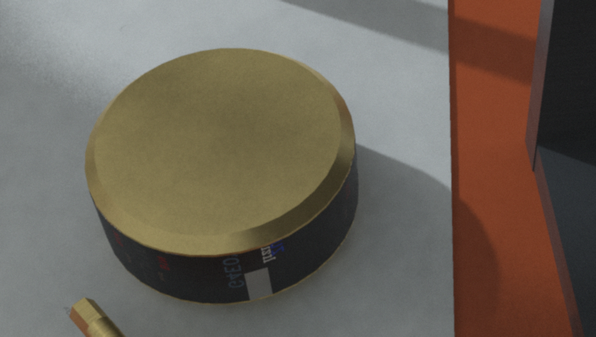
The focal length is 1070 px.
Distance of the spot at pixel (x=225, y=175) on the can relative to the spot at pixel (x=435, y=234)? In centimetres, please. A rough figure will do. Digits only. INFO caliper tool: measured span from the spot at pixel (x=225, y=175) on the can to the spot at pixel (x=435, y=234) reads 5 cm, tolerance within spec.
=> 5
